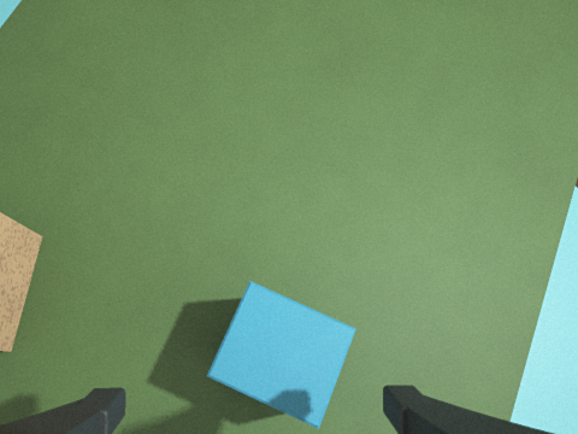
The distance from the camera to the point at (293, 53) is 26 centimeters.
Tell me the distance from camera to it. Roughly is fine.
The stated value is 26 centimeters.
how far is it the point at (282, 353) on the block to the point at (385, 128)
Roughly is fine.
14 centimeters
